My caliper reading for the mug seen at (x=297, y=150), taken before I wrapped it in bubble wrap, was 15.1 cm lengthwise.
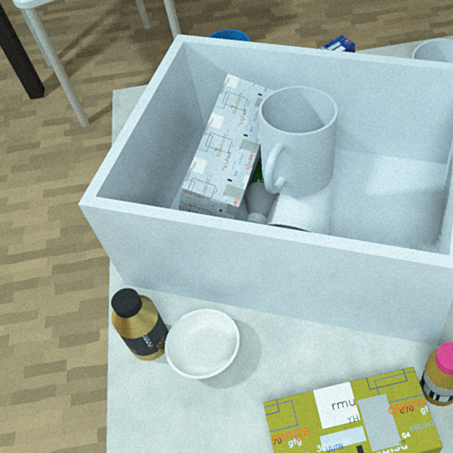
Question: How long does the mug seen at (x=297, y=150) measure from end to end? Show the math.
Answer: Real span ≈ 15.1 cm (your figure)
So the length is 15.1 cm.
